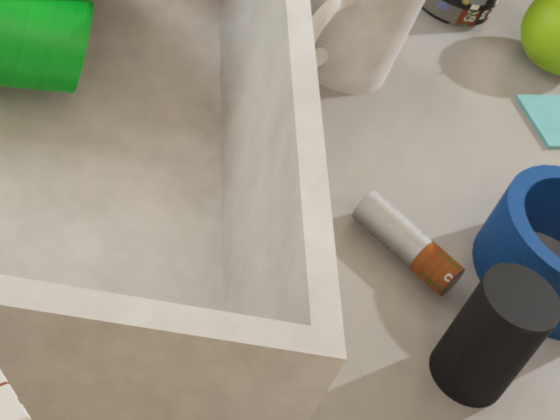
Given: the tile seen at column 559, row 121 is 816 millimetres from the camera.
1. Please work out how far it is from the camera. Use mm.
816 millimetres.
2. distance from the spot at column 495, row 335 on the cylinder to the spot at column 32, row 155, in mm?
262 millimetres.
